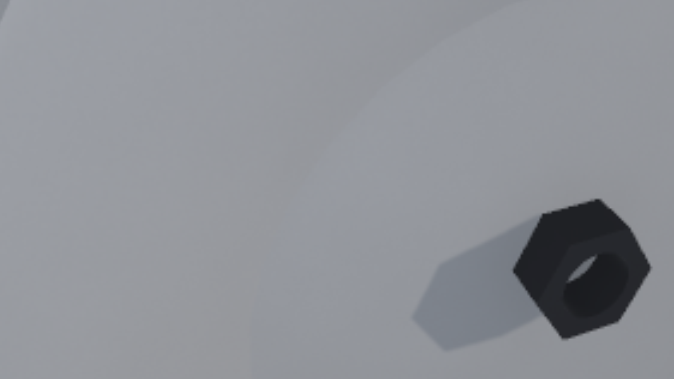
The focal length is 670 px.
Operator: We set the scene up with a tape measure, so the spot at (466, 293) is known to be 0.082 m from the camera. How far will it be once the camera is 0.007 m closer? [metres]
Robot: 0.075
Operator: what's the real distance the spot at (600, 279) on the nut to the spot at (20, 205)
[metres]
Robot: 0.069
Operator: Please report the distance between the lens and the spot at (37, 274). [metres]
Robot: 0.062
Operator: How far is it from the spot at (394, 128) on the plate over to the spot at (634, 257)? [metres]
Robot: 0.034
